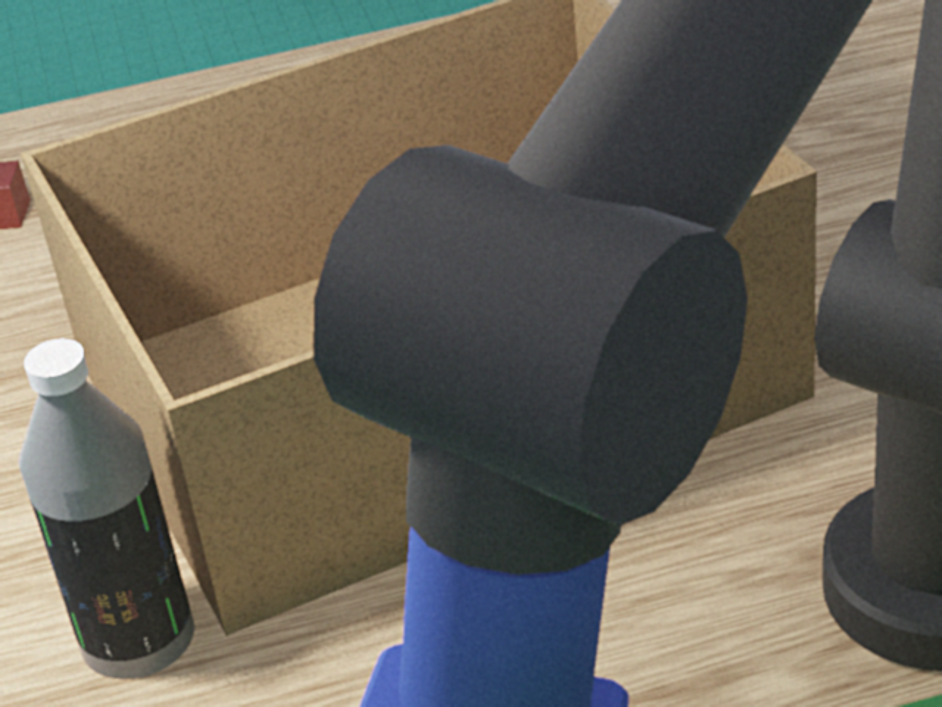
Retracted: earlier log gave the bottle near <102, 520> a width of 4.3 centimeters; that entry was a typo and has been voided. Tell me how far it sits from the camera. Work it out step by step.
Real size: about 6.6 cm
Endpoints: (38, 527), (157, 489)
Size in pixels = sqrt((157 - 38)^2 + (527 - 489)^2) = 125 px
Focal length: about 1930 px
Distance = focal length * real size / size in pixels = 1930 * 6.6 / 125 = 101.9 cm
